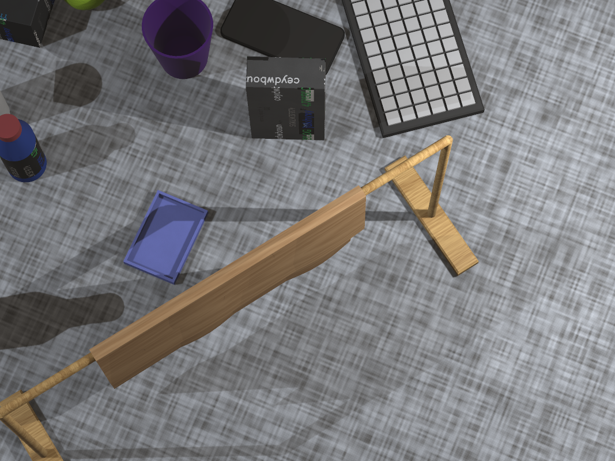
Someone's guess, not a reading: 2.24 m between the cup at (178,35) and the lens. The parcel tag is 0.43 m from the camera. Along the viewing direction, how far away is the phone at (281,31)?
The phone at (281,31) has a depth from the camera of 2 m.
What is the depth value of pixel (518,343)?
The z-distance from the camera to pixel (518,343) is 1.9 m.
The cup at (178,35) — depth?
The depth of the cup at (178,35) is 2.01 m.
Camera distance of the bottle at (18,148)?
The z-distance from the camera to the bottle at (18,148) is 1.86 m.
